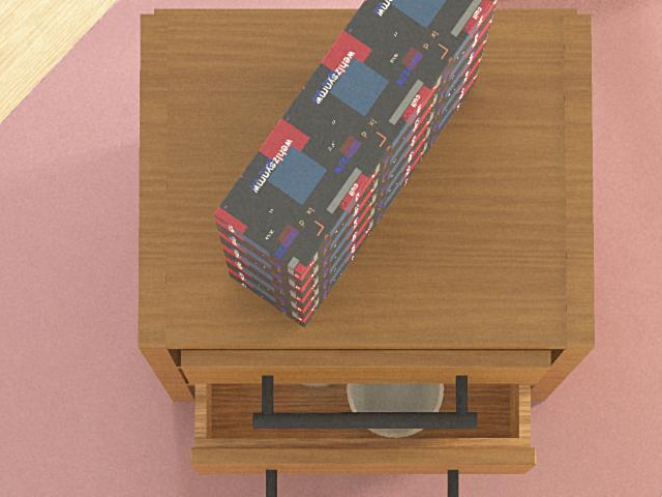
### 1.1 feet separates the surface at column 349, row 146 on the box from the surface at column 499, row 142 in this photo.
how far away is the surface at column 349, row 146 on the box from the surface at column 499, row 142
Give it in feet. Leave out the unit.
1.1

